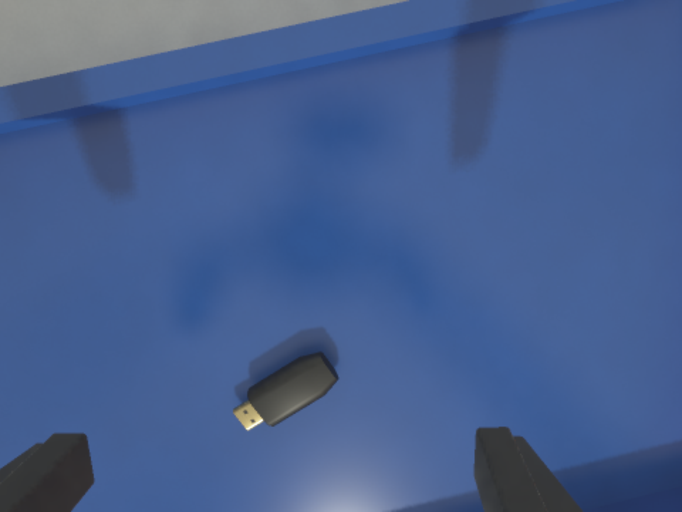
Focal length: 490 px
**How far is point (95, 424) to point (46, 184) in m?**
0.071

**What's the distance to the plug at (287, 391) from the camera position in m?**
0.142

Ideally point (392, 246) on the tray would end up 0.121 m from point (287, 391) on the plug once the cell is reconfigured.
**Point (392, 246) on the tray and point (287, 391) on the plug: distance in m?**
0.051

